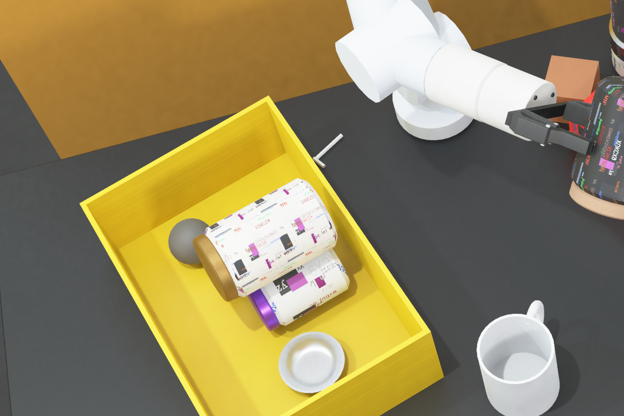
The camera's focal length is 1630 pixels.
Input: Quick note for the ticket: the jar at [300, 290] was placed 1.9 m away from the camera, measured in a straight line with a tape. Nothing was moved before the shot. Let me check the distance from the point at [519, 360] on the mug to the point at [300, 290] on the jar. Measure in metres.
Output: 0.3 m.
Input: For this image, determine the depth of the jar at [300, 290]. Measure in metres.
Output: 1.9 m.
